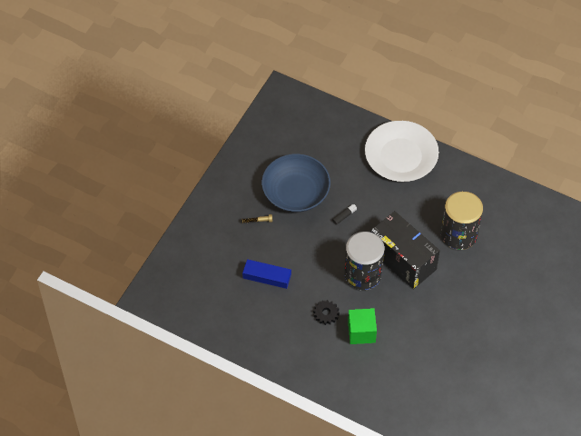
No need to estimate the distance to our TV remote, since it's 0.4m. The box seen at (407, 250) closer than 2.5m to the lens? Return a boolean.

false

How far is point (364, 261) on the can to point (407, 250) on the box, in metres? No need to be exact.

~0.1m

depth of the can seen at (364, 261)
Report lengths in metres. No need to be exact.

~3m

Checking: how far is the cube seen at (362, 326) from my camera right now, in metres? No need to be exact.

~3m

